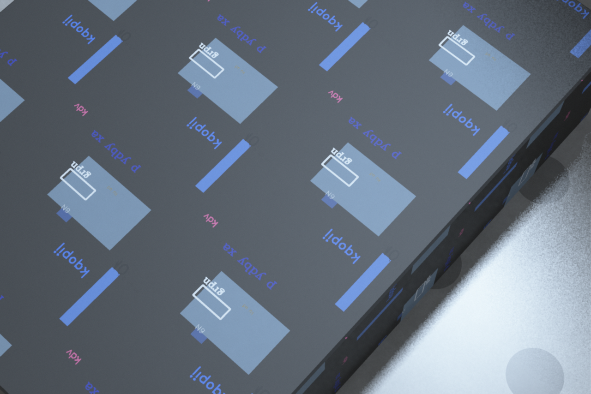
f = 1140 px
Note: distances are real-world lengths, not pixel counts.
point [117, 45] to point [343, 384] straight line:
5.2 in
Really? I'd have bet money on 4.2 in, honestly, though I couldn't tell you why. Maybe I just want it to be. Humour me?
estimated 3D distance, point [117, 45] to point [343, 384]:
5.2 in
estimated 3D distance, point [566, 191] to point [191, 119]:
5.5 in
